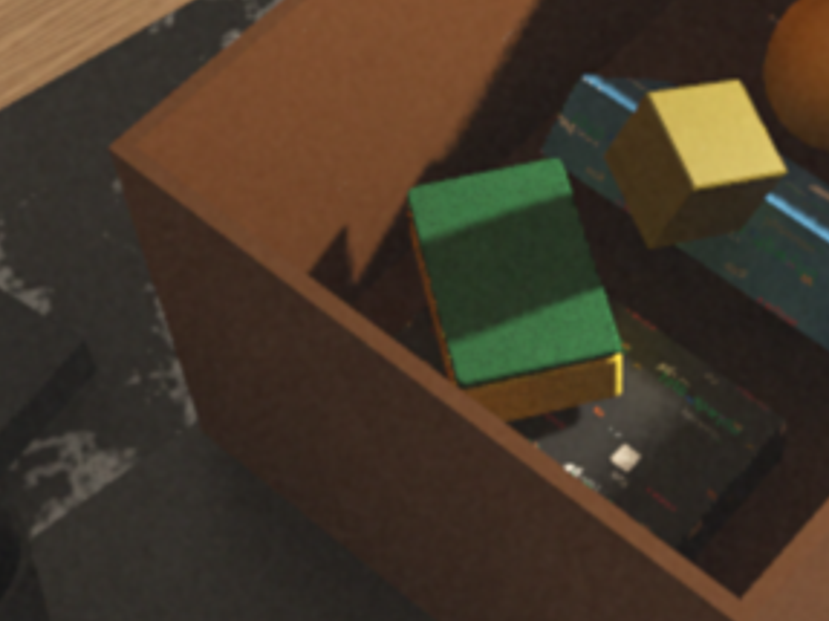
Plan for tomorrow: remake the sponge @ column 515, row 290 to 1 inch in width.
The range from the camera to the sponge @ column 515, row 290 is 37 inches.
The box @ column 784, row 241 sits 37 inches from the camera.
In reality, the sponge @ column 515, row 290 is 3 inches wide.
